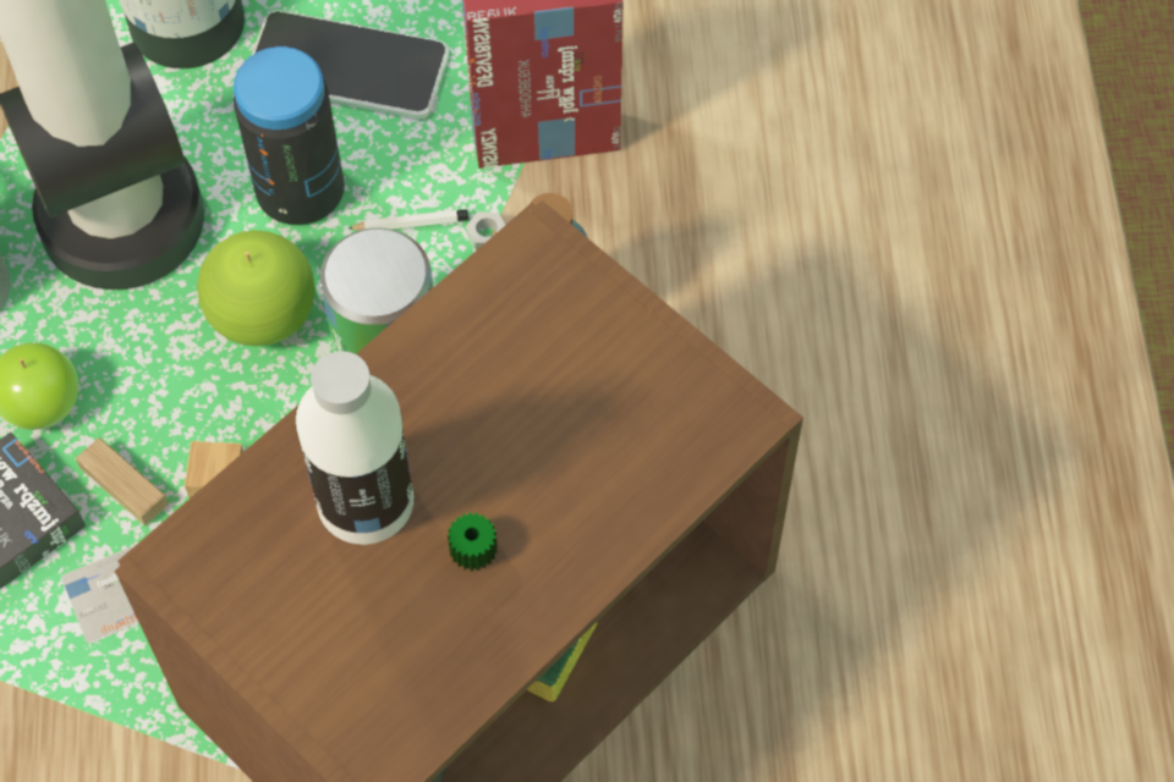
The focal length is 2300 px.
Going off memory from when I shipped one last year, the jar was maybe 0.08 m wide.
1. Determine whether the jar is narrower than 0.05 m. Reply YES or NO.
NO
